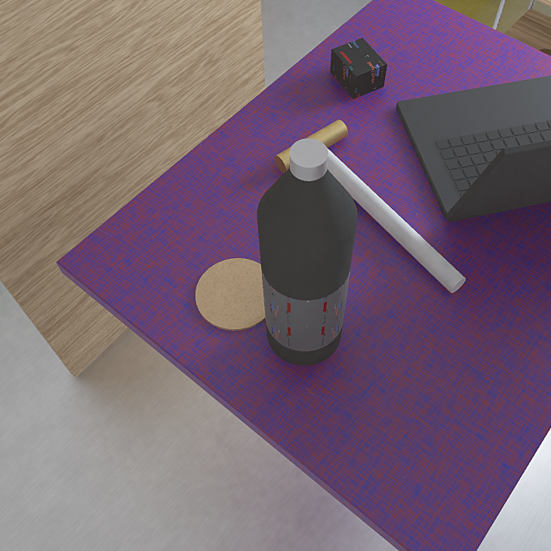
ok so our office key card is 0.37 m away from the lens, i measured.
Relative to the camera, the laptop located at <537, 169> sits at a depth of 0.7 m.
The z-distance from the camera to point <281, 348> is 0.72 m.
